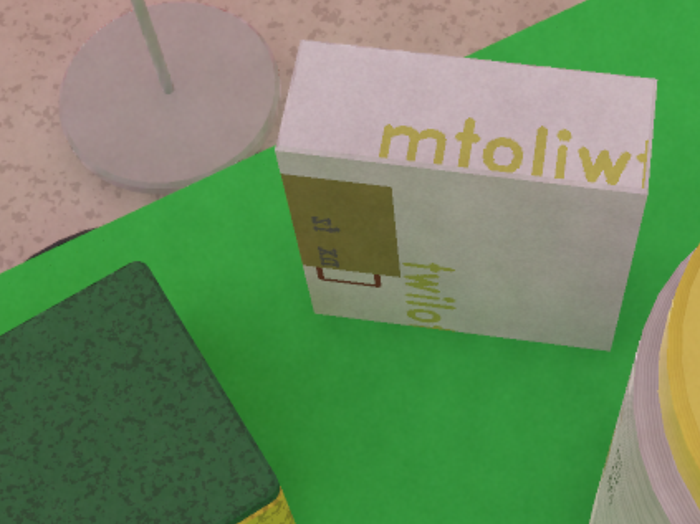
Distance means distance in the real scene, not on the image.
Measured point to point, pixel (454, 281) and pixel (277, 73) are 66.3 centimeters apart.
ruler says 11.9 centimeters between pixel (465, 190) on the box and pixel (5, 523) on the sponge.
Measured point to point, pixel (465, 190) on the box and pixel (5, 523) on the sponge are 11.9 centimeters apart.
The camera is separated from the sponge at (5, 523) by 30.2 centimeters.
